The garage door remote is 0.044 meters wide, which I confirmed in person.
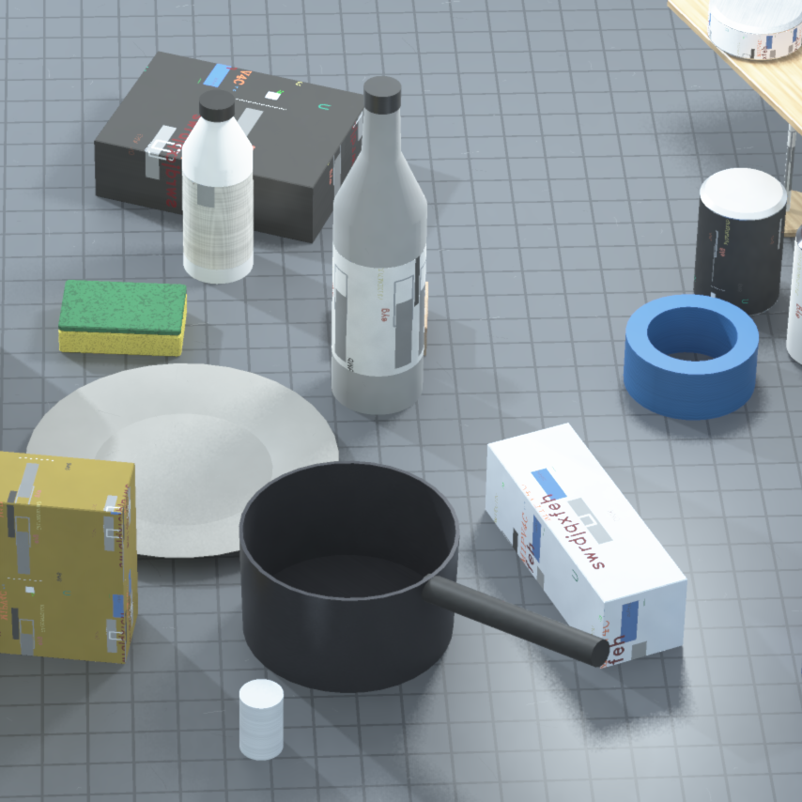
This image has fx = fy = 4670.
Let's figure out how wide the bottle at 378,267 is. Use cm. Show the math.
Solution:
Distance: about 378.1 cm
Endpoints: (332, 244), (425, 246)
Size in pixels = sqrt((425 - 332)^2 + (246 - 244)^2) = 93 px
Actual size = distance * size in pixels / focal length = 378.1 * 93 / 4670 = 7.5 cm
